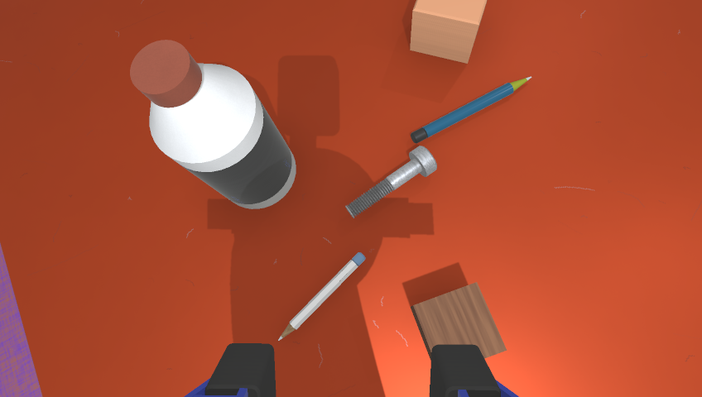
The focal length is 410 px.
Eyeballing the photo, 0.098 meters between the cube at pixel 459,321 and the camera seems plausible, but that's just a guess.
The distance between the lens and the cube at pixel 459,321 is 0.249 meters.
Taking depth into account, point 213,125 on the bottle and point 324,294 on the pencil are 0.145 meters apart.
